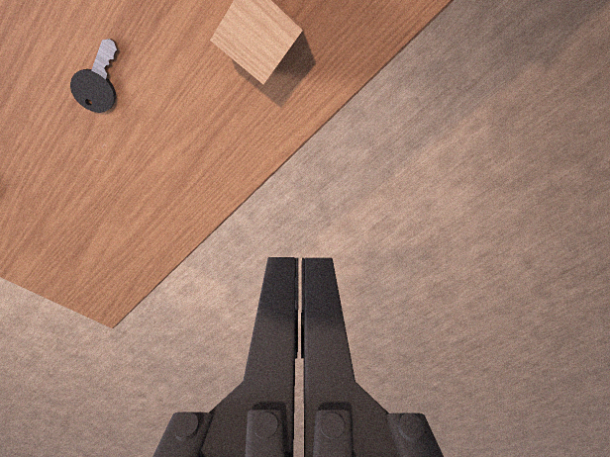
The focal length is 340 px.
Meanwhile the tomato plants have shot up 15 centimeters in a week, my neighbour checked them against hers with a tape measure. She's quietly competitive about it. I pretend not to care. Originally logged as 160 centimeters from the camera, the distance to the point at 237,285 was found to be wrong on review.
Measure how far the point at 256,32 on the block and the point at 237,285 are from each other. 120.2 centimeters
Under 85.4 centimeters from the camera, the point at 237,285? Nope
